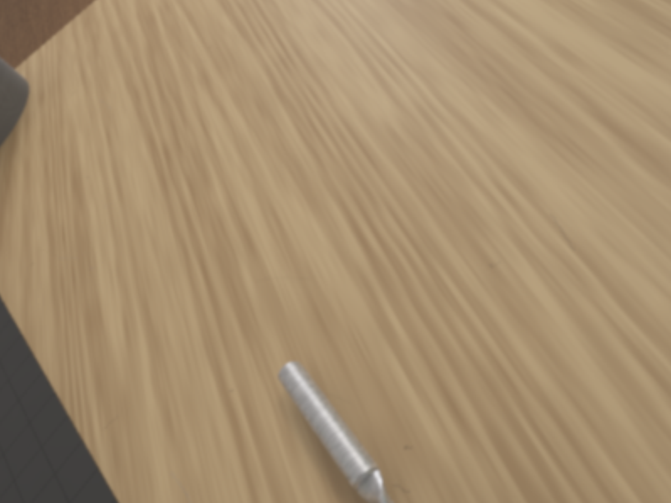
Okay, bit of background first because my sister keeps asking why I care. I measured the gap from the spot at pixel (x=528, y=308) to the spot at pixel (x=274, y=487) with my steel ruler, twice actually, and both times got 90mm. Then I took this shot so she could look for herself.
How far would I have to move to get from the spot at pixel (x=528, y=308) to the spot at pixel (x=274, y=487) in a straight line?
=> 90mm
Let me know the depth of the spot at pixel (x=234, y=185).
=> roughly 248mm
